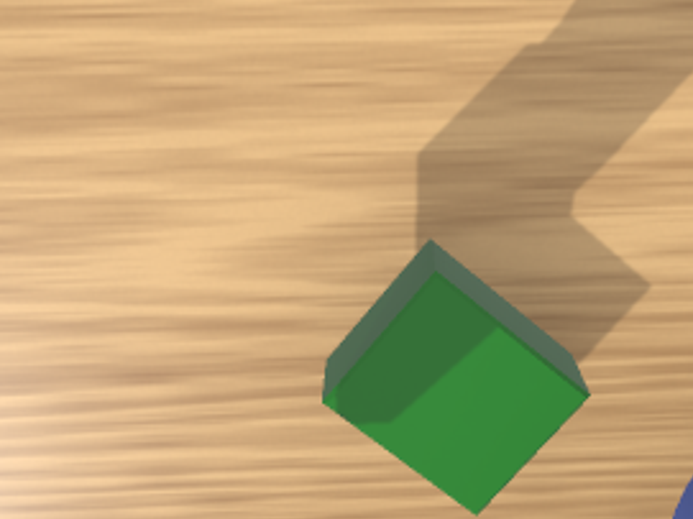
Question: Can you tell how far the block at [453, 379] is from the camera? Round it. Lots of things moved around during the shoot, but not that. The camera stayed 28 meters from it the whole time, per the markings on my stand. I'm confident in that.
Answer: 28 meters can't be right. It looks like about 0.15 meters.

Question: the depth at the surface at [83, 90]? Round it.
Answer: 0.15 meters.

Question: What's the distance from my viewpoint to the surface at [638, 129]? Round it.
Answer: 0.15 meters.

